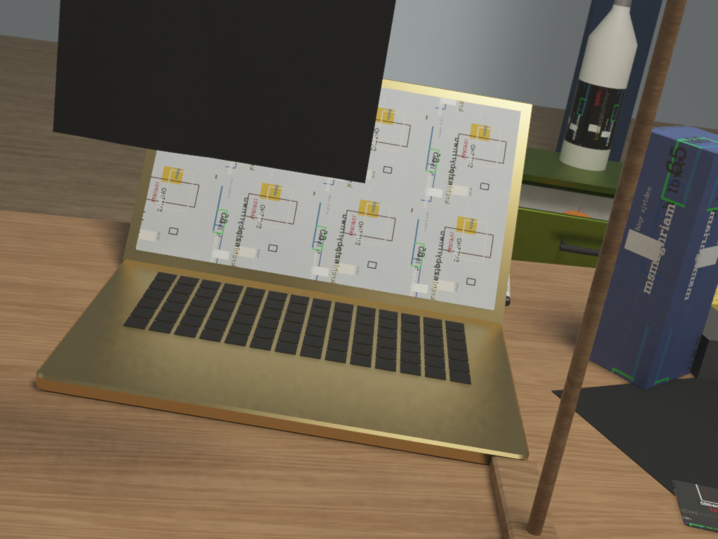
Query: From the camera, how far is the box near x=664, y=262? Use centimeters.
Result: 78.3
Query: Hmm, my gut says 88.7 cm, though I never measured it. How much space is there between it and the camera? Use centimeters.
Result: 78.3
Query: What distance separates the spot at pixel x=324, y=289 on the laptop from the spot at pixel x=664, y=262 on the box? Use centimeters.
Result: 28.3
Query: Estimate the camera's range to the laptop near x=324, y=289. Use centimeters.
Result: 86.4
